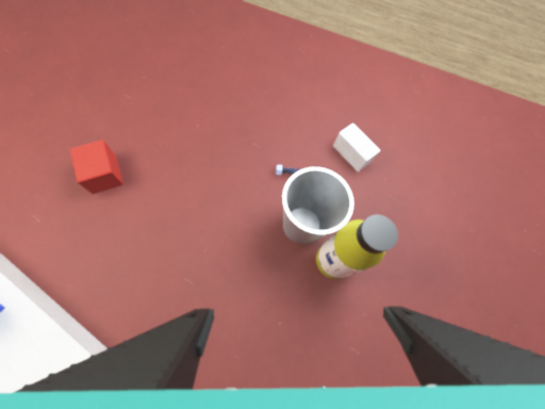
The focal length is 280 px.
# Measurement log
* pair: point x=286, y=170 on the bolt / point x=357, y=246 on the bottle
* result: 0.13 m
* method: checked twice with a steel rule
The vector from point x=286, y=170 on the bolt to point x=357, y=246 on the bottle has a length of 0.13 m.
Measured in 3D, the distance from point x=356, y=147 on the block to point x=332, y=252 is 0.13 m.
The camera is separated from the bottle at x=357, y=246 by 0.19 m.
